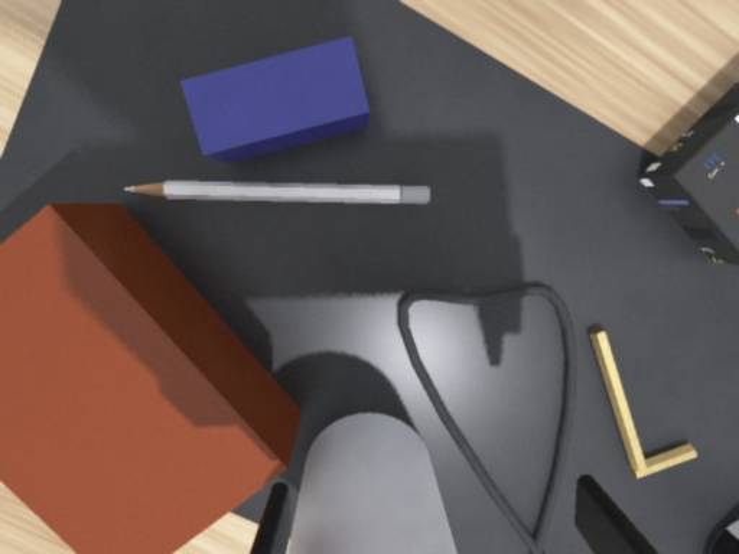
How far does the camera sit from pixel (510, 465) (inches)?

9.2 in

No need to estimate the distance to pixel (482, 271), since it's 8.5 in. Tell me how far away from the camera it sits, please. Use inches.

8.5 in

